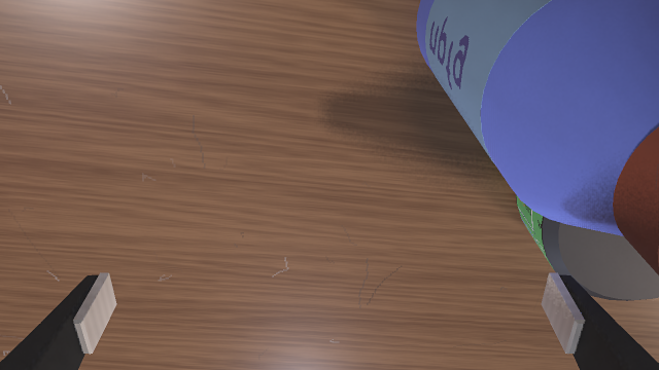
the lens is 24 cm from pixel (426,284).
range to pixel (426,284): 24 cm.
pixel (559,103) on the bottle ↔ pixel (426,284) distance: 15 cm.
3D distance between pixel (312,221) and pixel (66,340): 13 cm.
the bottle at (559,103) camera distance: 10 cm.
